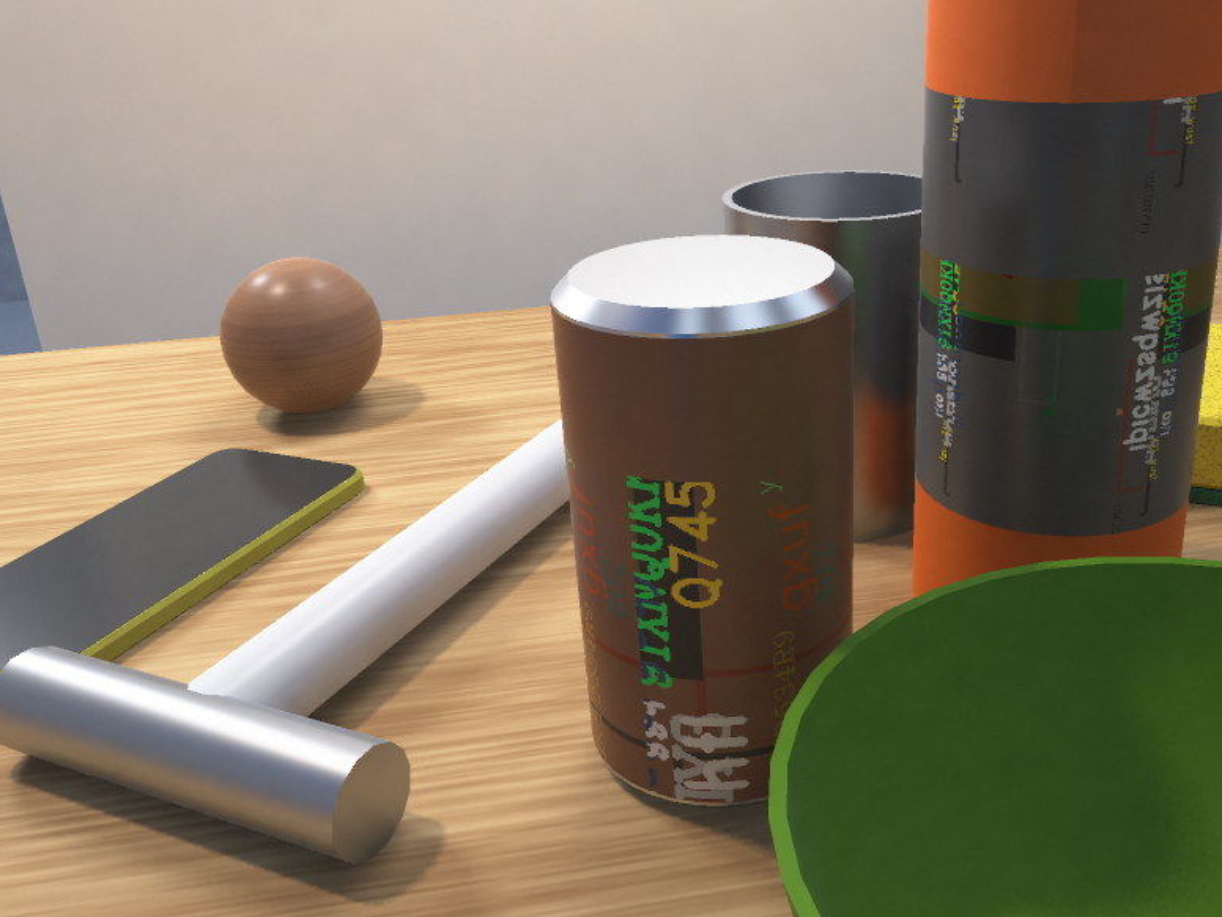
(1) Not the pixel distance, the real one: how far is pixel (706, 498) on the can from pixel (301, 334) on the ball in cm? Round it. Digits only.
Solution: 30
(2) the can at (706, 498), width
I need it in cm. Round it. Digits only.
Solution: 6
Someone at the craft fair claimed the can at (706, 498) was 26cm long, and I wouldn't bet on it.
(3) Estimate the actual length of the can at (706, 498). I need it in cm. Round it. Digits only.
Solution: 13
